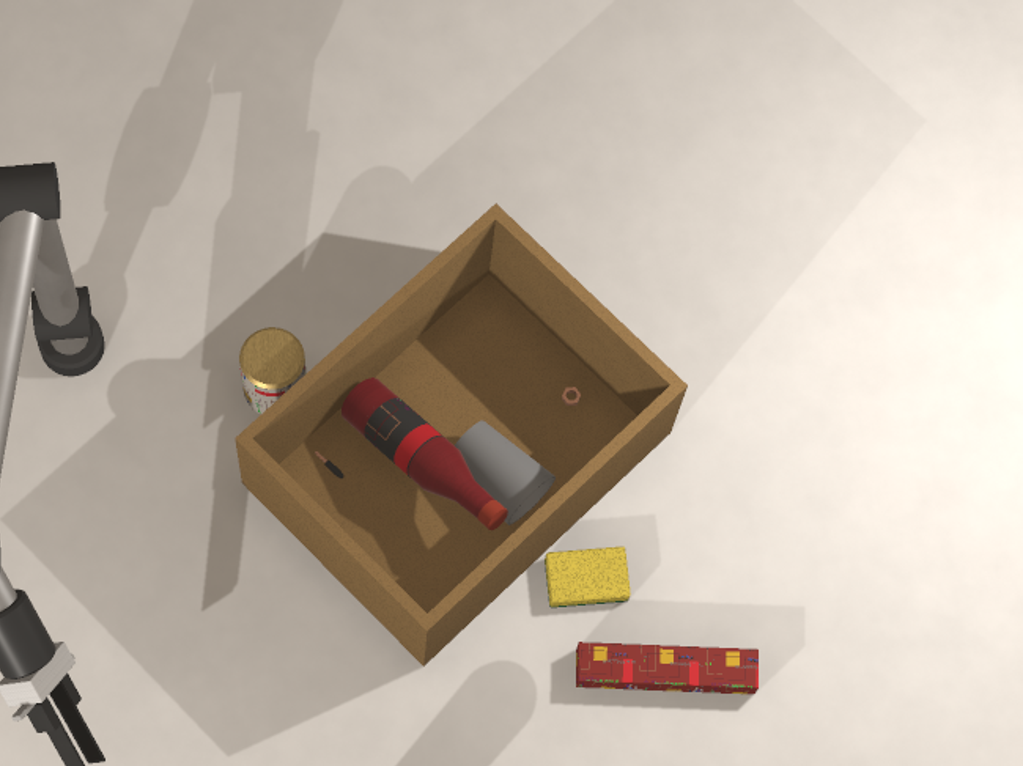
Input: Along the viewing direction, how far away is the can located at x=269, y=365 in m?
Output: The can located at x=269, y=365 has a depth from the camera of 2.92 meters.
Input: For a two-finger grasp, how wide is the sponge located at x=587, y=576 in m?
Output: The span of the sponge located at x=587, y=576 from edge to edge is 0.06 meters.
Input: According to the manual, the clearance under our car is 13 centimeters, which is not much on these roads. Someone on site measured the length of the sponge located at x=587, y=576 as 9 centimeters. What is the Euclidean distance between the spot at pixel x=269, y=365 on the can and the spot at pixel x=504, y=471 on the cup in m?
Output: In the real scene, the spot at pixel x=269, y=365 on the can and the spot at pixel x=504, y=471 on the cup are separated by 0.28 meters, point to point.
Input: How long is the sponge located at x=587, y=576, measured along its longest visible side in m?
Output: The true length of the sponge located at x=587, y=576, not its pixel size, is 0.09 meters.
